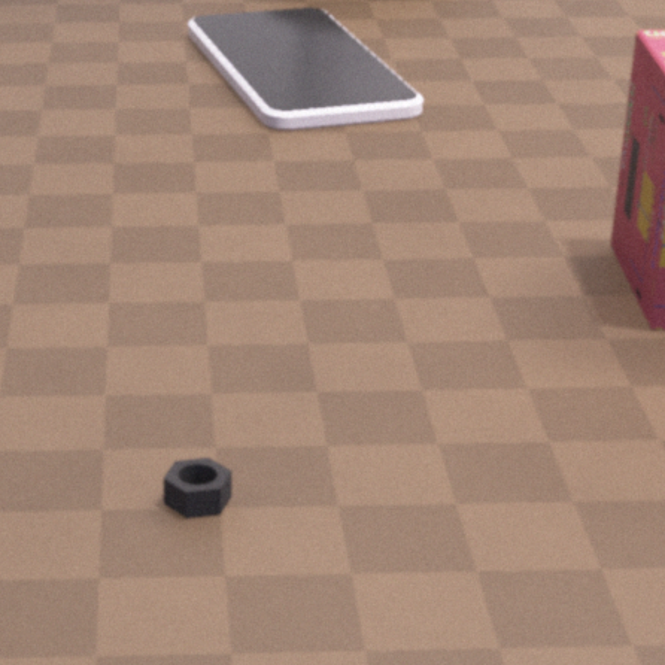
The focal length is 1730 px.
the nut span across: 1.7 centimeters
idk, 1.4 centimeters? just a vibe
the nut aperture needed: 1.7 centimeters
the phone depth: 75.6 centimeters
